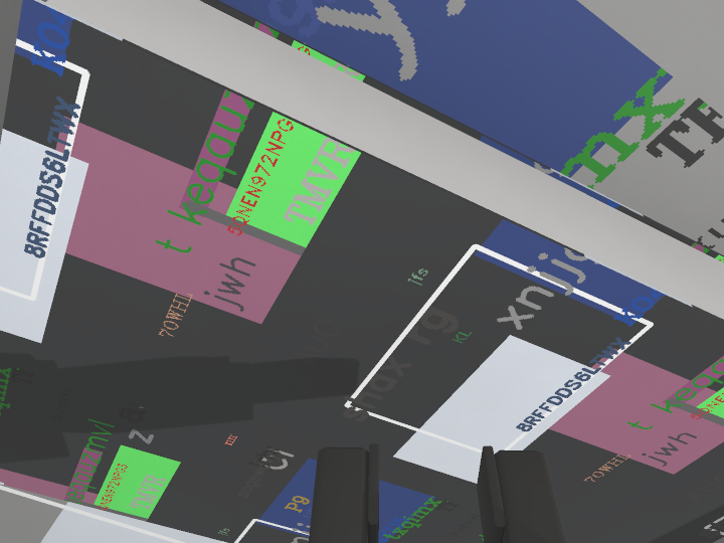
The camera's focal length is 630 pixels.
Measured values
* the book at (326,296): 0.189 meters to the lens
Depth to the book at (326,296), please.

0.189 meters

